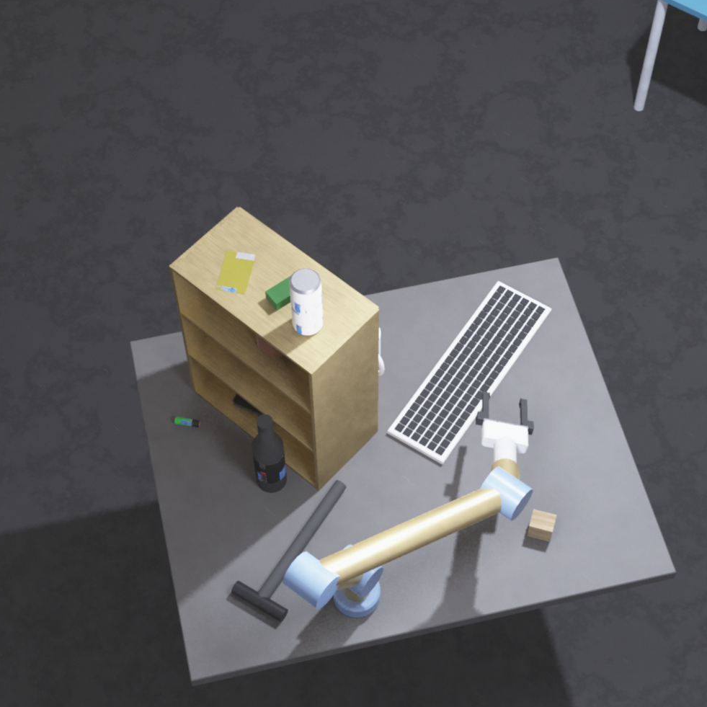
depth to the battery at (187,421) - 299 centimeters.
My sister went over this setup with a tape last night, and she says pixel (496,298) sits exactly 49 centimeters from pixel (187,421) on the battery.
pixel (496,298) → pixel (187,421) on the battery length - 49 centimeters.
